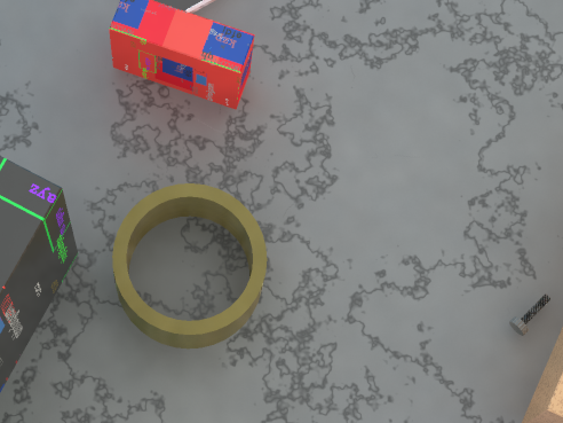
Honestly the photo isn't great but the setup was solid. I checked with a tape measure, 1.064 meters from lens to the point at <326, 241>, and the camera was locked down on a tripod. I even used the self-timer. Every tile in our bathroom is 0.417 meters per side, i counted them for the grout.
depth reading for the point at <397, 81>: 1.093 meters.
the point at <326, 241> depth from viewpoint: 1.064 meters.
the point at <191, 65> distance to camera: 1.029 meters.
